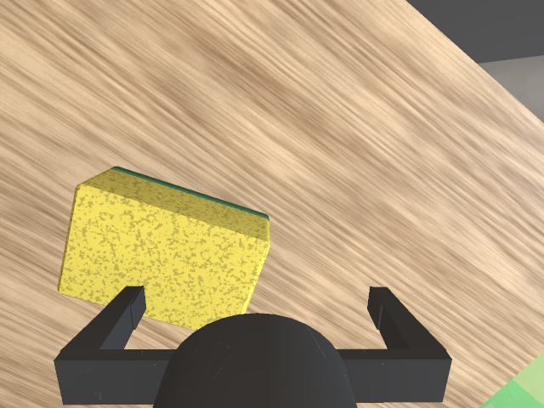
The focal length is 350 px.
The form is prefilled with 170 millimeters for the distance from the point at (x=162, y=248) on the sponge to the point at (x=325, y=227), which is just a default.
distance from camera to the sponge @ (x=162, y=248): 157 millimeters.
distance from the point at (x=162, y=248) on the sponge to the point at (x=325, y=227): 90 millimeters.
